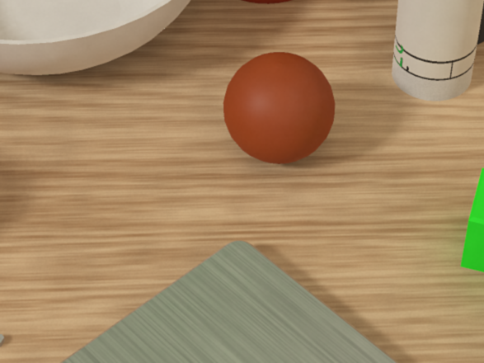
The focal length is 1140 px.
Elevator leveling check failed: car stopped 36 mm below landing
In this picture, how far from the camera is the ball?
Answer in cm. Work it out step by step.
Actual size ≈ 5.5 cm
Edge pixels: (223, 108), (334, 108)
Size in pixels = 334 − 223 = 111 px
Distance from the camera = focal length × actual size / size in pixels = 1140 × 5.5 / 111 = 56.5 cm
